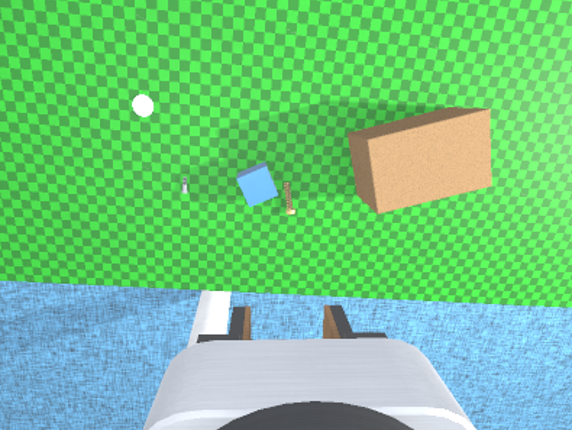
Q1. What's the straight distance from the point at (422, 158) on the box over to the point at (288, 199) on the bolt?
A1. My estimate is 16.8cm.

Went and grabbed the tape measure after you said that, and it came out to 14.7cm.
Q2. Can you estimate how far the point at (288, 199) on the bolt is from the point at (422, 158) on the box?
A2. It's 14.7cm.

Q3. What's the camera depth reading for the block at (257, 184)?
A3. 38.9cm.

